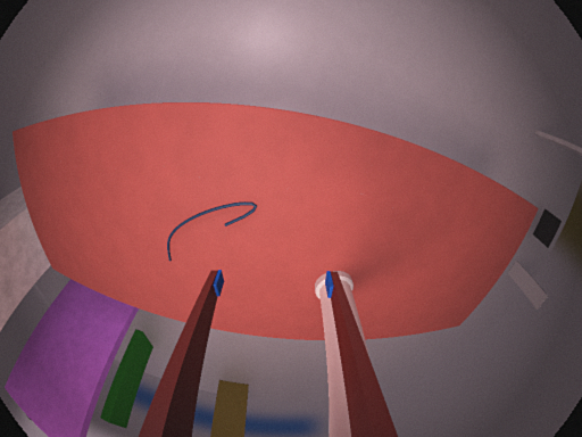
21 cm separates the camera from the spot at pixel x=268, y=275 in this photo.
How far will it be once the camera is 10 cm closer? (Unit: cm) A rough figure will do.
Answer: 11 cm
